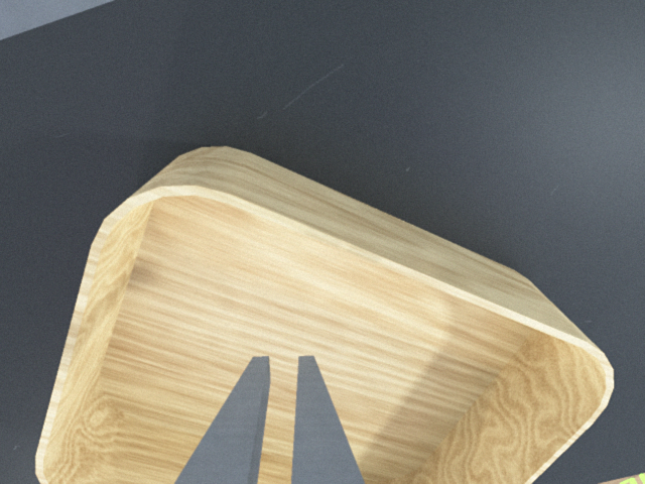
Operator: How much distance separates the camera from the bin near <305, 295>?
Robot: 18.2 centimetres
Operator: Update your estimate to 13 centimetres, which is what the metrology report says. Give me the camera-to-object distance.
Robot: 13 centimetres
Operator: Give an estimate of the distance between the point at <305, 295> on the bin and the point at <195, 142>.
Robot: 5.8 centimetres
